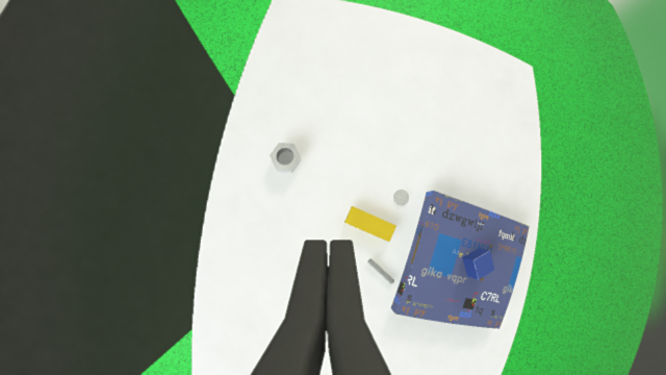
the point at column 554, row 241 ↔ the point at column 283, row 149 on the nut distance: 184 centimeters
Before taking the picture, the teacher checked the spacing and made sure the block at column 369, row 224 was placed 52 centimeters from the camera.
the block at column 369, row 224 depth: 52 centimeters
